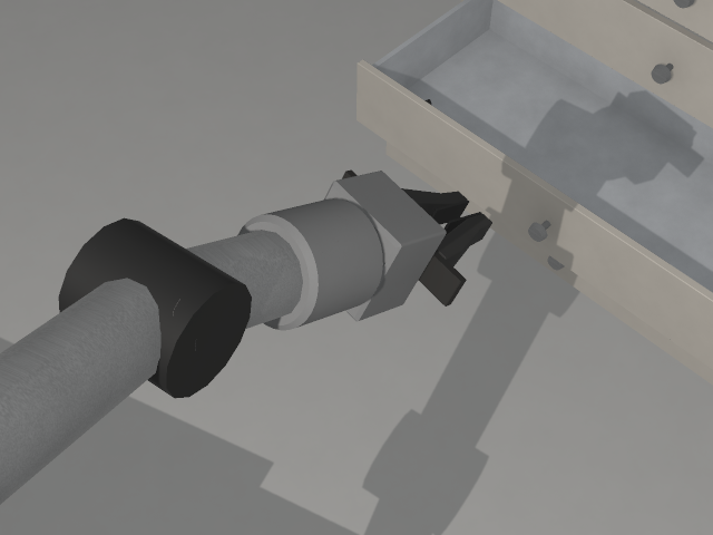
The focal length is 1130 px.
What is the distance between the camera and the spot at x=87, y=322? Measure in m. It's roughly 0.431 m from the lens.
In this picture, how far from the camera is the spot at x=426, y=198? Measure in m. 0.642 m, roughly.
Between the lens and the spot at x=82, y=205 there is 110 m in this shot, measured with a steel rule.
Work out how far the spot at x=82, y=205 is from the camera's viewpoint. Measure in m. It looks closer to 2.012 m, so I'd double-check that 110 m.
